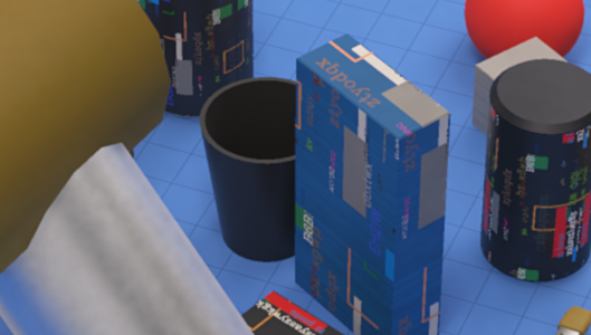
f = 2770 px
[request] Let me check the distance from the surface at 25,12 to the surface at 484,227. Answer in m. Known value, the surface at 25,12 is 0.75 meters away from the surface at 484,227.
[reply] 0.75 metres
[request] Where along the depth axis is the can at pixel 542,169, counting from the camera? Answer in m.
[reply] 2.082 metres
